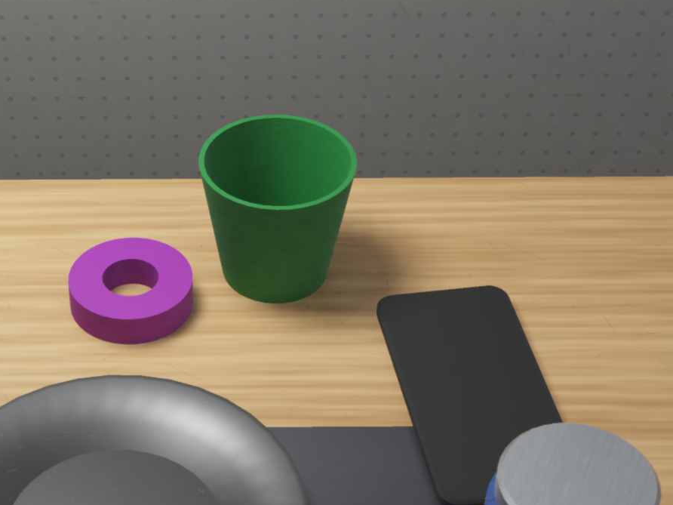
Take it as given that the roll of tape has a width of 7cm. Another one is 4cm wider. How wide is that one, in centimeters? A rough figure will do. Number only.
11
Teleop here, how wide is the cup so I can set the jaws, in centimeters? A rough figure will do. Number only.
8
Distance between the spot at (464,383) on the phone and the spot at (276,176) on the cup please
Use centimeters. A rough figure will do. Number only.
17
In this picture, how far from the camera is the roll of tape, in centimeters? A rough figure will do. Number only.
90
